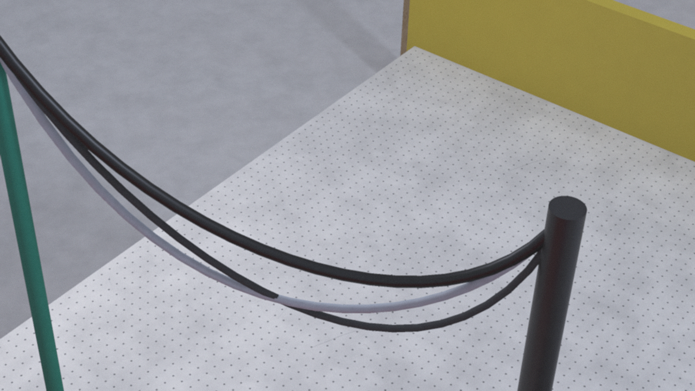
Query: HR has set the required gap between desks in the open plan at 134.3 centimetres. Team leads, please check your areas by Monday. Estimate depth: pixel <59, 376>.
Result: Estimated at 92.5 centimetres.
